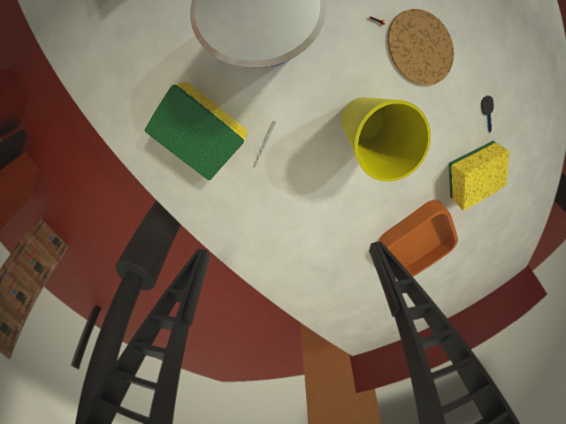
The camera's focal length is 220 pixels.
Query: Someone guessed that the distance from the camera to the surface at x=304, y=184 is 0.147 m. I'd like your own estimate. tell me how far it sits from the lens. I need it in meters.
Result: 0.272
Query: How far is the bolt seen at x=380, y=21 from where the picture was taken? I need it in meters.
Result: 0.152
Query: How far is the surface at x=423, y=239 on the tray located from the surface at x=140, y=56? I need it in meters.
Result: 0.486
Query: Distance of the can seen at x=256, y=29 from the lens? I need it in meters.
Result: 0.088
